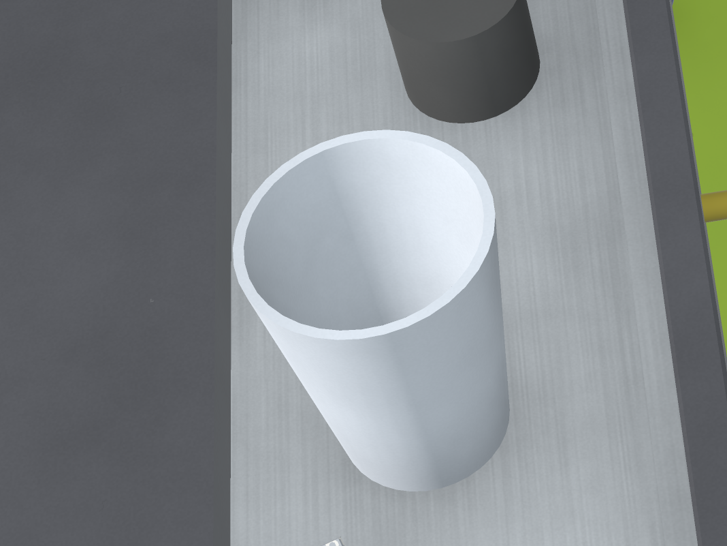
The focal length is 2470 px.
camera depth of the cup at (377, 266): 70.2 cm
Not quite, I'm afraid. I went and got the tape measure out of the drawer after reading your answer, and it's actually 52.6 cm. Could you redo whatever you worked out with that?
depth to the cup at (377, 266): 52.6 cm
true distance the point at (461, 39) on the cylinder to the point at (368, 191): 6.9 cm
